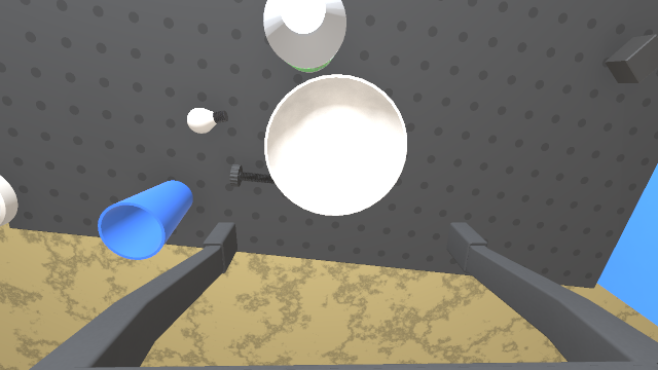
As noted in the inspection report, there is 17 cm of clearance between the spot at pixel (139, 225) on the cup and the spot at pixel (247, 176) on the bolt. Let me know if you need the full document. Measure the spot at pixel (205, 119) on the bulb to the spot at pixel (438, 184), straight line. Straight-line distance, the spot at pixel (205, 119) on the bulb to the spot at pixel (438, 184): 39 cm.
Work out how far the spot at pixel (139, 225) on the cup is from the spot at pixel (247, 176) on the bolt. Measured in 3D, the distance from the spot at pixel (139, 225) on the cup to the spot at pixel (247, 176) on the bolt is 17 cm.
